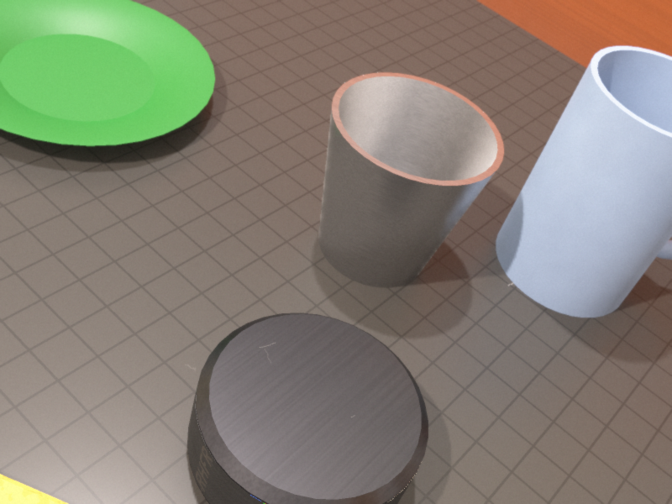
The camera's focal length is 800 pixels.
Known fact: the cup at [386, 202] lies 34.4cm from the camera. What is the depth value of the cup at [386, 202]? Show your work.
Distance = 34.4 cm (your figure)
Answer: 34.4 cm
